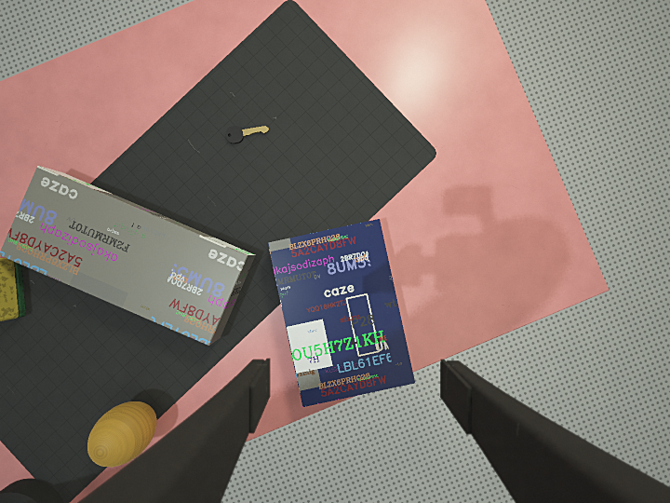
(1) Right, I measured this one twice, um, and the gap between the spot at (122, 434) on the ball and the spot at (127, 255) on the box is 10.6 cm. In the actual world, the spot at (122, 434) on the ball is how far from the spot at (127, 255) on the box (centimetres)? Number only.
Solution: 10.6
